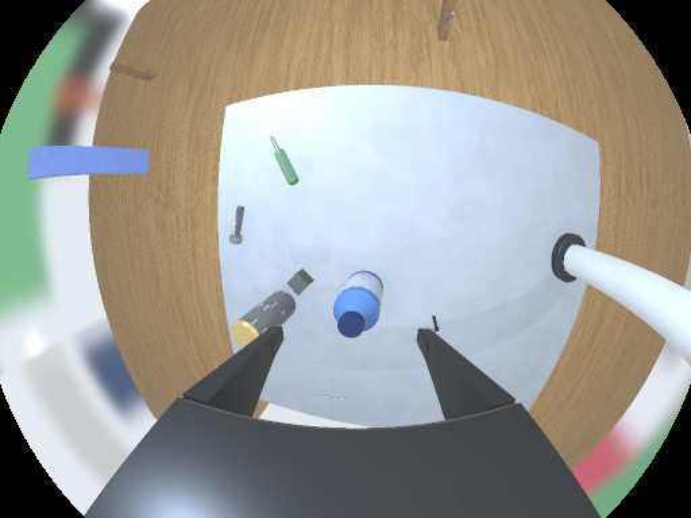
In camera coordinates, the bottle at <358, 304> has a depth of 27 centimeters.
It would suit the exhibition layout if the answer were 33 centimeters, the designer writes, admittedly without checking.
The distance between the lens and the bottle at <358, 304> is 27 centimeters.
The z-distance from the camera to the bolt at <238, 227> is 39 centimeters.
